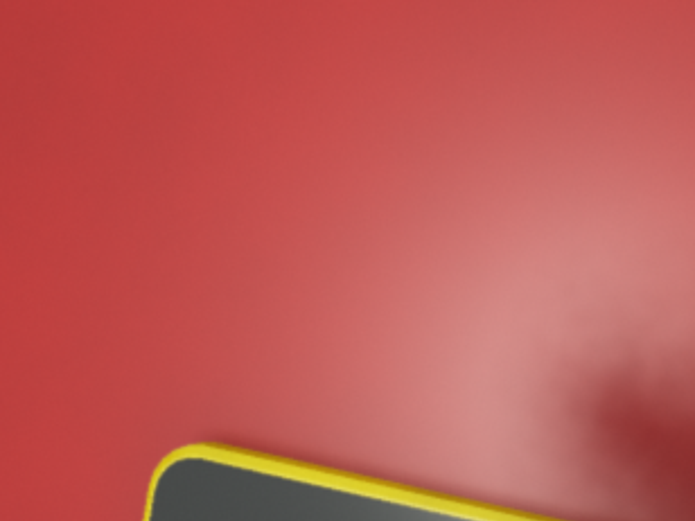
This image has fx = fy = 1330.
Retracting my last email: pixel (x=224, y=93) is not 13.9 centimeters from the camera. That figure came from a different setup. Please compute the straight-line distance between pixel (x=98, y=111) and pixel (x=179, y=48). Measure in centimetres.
Around 2.1 centimetres, point to point.
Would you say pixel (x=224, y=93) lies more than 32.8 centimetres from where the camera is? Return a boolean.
false
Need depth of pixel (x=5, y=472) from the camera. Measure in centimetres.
Roughly 28 centimetres from the viewpoint.
